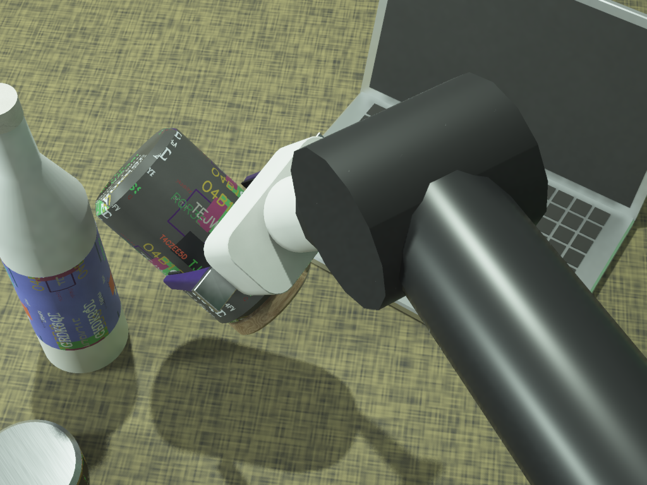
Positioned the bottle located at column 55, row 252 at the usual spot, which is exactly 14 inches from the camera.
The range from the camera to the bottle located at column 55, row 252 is 14 inches.
